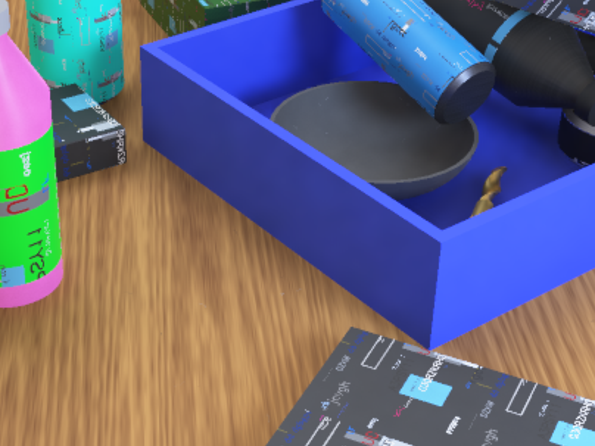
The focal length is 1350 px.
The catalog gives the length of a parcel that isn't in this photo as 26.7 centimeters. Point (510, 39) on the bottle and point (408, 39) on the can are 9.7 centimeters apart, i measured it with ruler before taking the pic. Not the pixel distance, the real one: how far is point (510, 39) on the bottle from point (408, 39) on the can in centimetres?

9.7 centimetres

